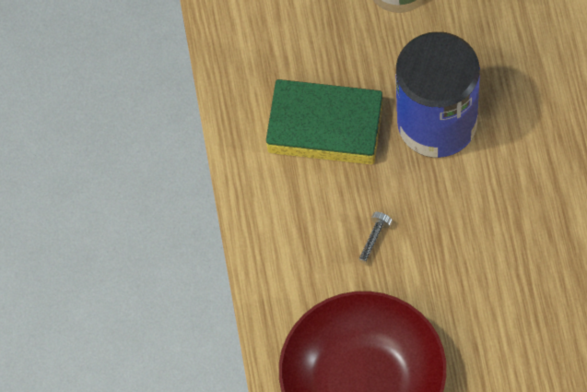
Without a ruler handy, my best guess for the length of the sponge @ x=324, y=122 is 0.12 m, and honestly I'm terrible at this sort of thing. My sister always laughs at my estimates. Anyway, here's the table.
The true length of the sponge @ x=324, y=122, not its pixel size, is 0.1 m.
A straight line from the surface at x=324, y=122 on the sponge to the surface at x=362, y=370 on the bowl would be 0.24 m long.
